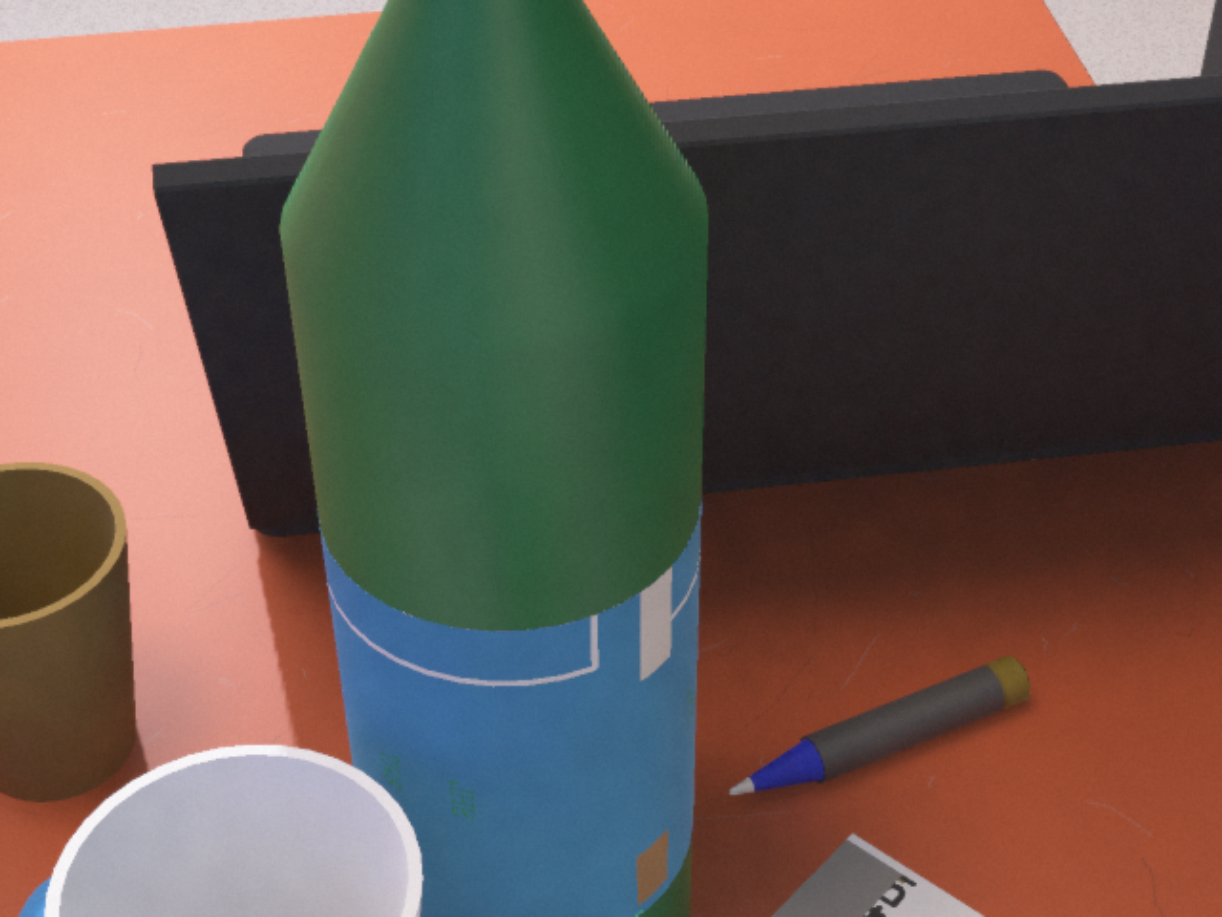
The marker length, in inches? 3.9
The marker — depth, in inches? 24.1
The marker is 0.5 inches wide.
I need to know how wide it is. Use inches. 0.5
